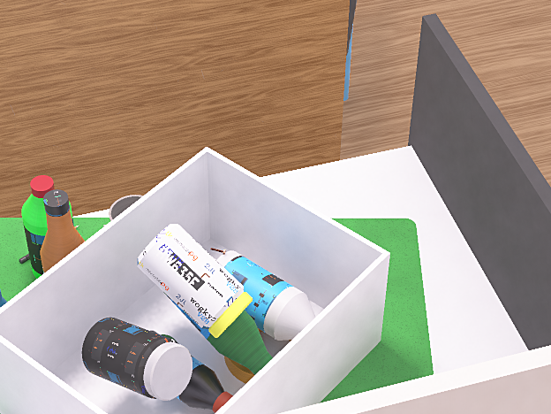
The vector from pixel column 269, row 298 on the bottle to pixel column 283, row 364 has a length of 16 cm.
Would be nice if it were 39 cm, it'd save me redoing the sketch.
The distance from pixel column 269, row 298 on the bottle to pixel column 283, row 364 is 16 cm.
